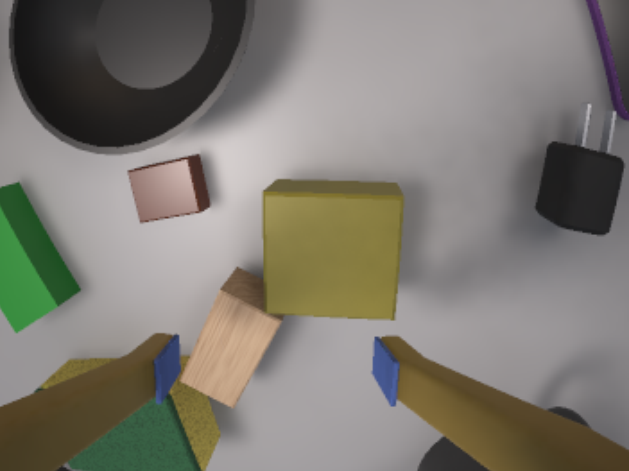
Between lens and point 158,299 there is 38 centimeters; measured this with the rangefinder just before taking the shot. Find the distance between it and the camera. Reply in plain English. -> Point 158,299 sits 38 centimeters from the camera.
